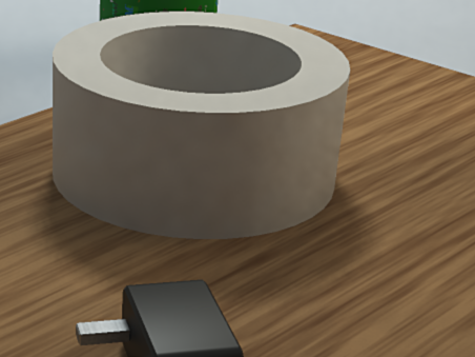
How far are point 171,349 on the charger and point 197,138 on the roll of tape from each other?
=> 4.3 inches
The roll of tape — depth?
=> 16.5 inches
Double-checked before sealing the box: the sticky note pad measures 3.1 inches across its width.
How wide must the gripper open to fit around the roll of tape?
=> 4.2 inches
